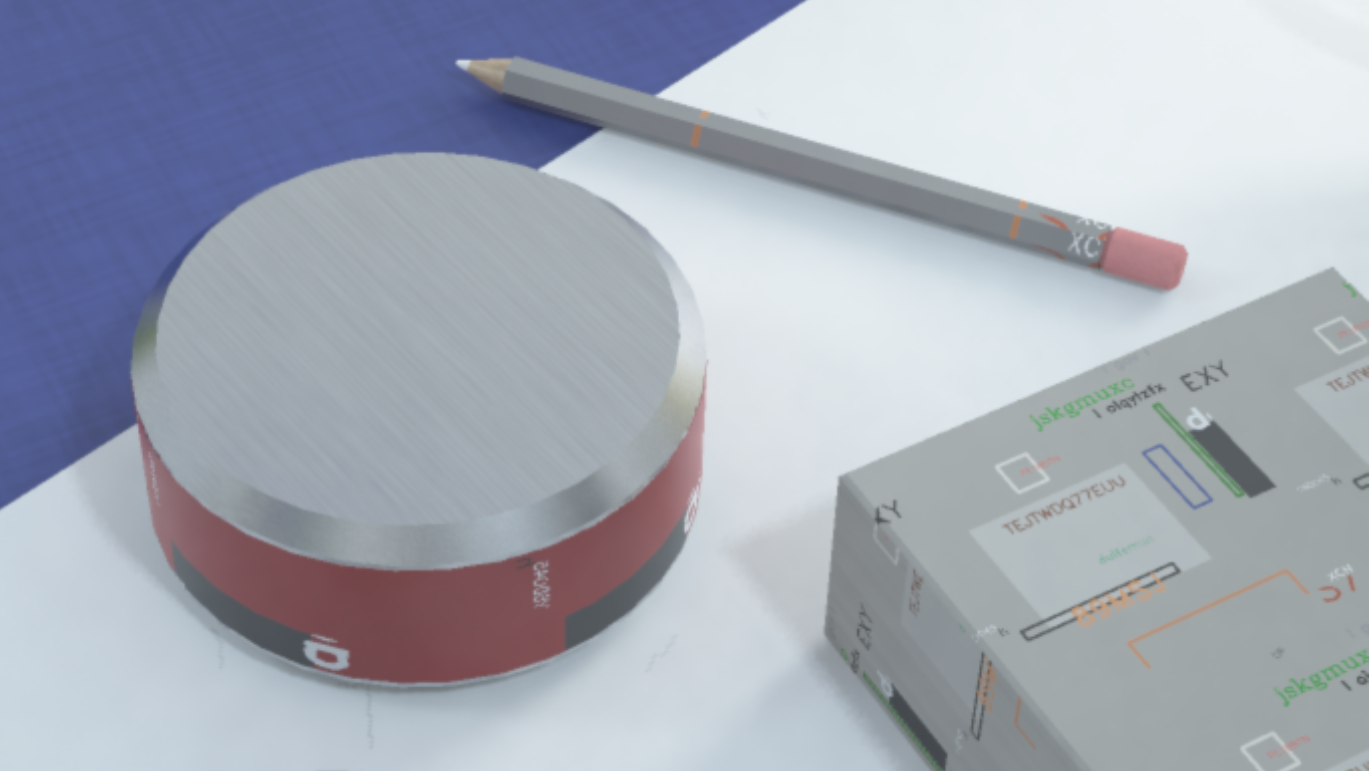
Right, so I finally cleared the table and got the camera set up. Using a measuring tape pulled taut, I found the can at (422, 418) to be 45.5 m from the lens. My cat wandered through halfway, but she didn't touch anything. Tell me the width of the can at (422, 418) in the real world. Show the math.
45.5 m can't be right, so I'll go by the picture.
Distance ≈ 45.5 cm
Opposite edges: (137, 419), (703, 419)
Size in the image = 703 − 137 = 566 px
Focal length ≈ 3140 px
True size = distance × size in the image / focal length = 45.5 × 566 / 3140 = 8.2 cm
